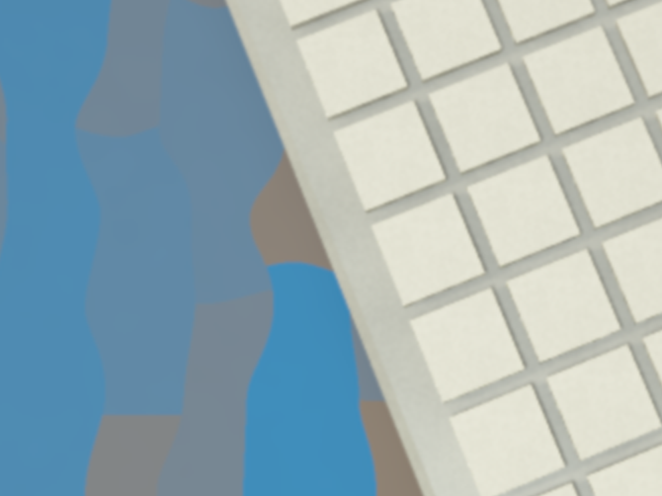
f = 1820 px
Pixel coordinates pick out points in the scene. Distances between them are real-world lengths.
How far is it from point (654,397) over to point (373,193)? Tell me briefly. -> Close to 64 millimeters.
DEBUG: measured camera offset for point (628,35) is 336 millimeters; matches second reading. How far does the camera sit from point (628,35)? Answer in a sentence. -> The camera is 336 millimeters from point (628,35).
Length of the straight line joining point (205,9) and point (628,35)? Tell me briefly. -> 85 millimeters
